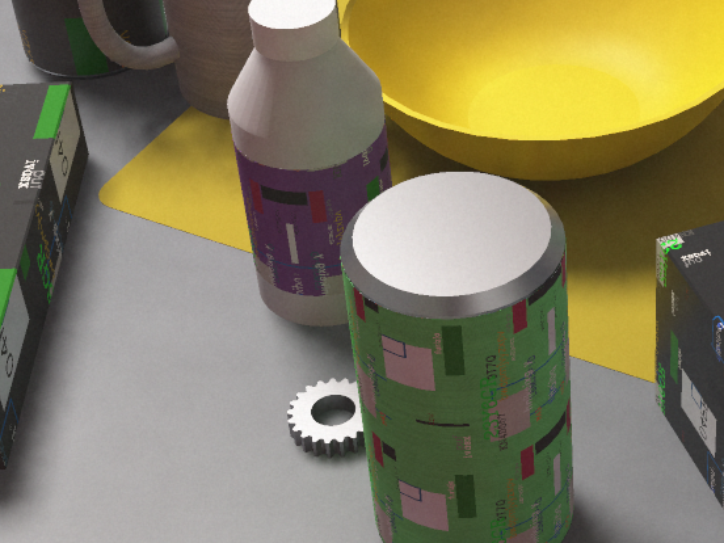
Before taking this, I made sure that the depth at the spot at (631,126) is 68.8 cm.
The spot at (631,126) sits 68.8 cm from the camera.
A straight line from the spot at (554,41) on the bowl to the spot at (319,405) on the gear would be 24.1 cm long.
